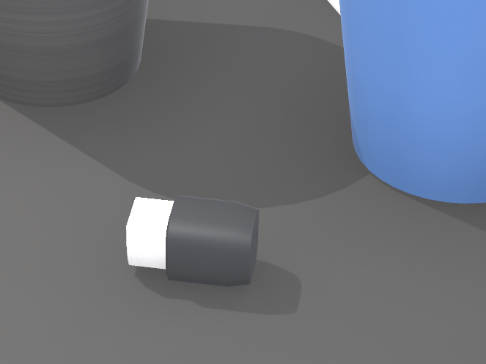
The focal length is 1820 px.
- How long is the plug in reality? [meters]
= 0.035
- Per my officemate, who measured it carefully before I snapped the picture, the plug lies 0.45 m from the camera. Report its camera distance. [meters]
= 0.45
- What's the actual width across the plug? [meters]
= 0.021
